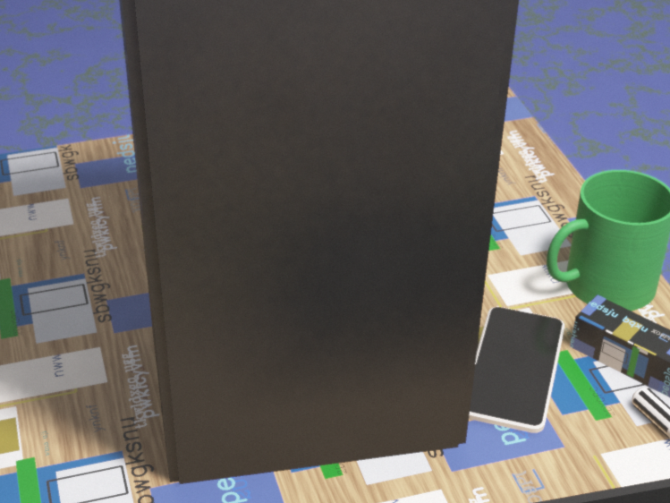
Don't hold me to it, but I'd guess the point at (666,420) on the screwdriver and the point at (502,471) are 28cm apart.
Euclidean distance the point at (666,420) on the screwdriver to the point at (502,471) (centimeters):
15
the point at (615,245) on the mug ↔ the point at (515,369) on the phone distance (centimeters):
15
